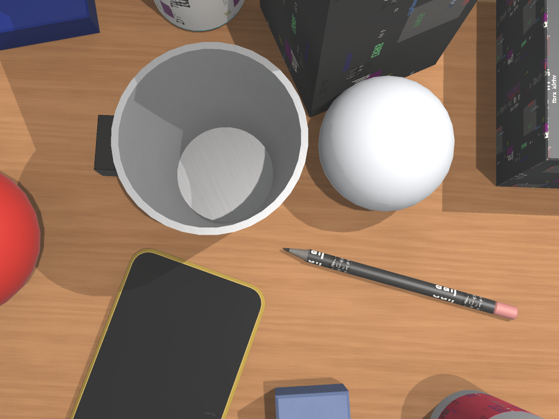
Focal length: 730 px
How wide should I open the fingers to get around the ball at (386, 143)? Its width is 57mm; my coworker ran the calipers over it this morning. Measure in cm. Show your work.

Actual span ~ 5.7 cm (your figure)
Answer: 5.7 cm
